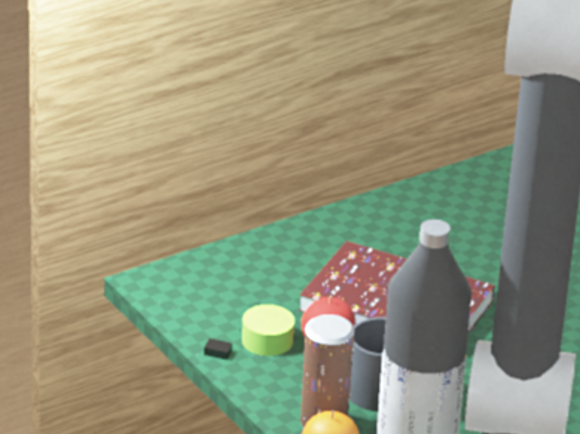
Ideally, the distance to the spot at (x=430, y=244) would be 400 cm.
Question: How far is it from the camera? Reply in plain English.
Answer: In camera coordinates, the spot at (x=430, y=244) has a depth of 298 cm.

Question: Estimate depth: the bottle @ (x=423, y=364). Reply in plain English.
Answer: Along the camera's viewing axis, the bottle @ (x=423, y=364) is 303 cm out.

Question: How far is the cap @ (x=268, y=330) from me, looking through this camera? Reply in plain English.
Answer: The depth of the cap @ (x=268, y=330) is 331 cm.

